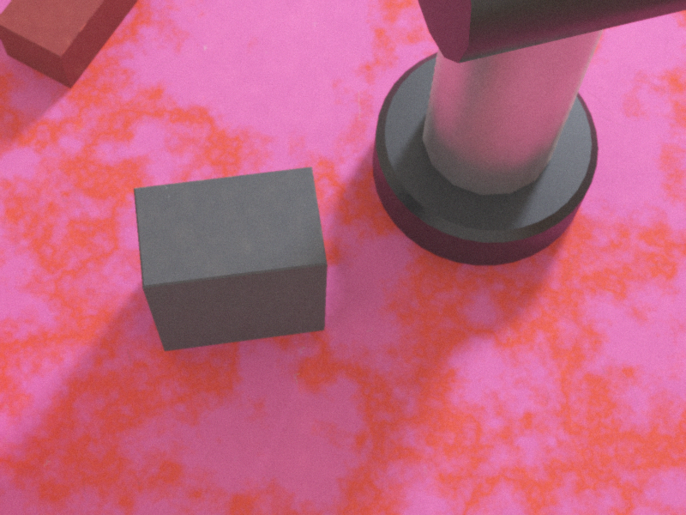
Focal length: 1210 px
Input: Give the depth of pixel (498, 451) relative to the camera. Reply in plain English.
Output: The z-distance from the camera to pixel (498, 451) is 52.8 cm.
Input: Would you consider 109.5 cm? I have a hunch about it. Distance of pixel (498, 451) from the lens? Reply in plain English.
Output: Seen from the camera, pixel (498, 451) lies at a depth of 52.8 cm.
